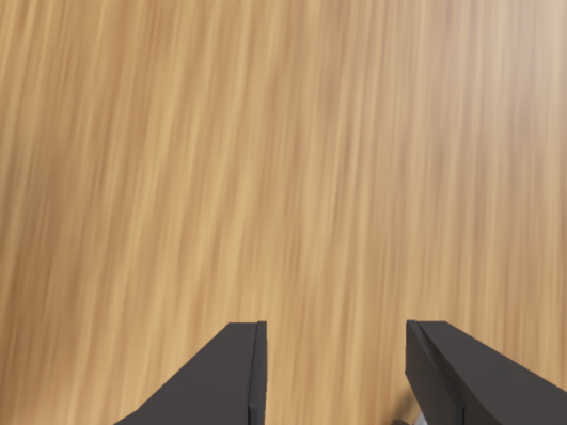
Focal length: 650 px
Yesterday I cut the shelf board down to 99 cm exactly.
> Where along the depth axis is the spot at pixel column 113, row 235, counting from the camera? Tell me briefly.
17.8 cm.
